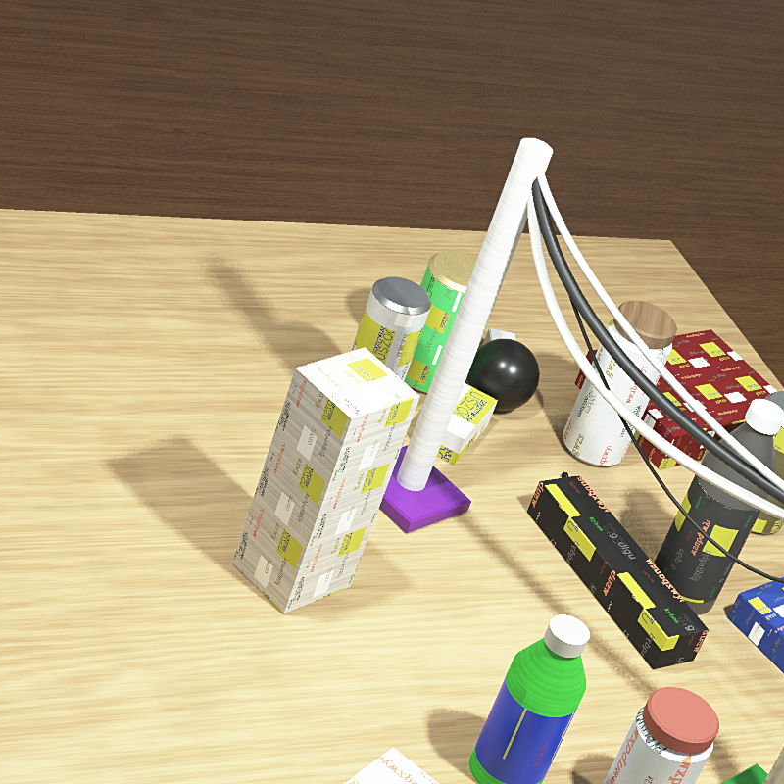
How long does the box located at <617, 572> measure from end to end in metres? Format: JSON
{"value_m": 0.21}

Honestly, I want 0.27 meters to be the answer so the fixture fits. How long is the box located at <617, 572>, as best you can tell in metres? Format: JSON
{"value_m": 0.21}

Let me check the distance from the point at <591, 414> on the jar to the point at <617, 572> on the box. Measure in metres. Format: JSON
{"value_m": 0.2}

